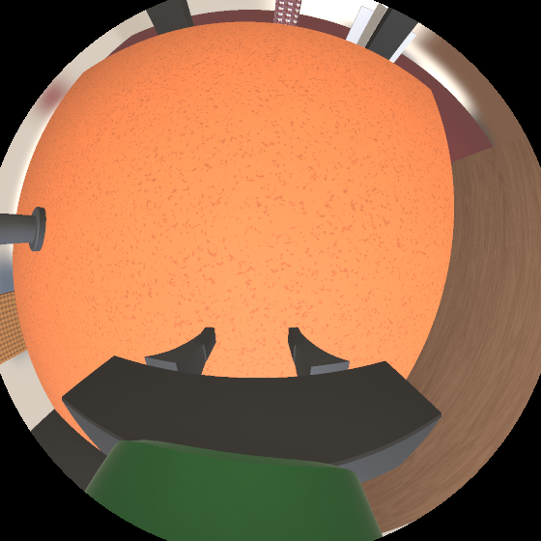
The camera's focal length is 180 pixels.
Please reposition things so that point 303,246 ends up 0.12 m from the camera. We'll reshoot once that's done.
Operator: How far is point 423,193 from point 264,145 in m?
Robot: approx. 0.208 m
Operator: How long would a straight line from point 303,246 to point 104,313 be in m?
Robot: approx. 0.256 m
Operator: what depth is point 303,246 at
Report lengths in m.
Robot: approx. 0.161 m
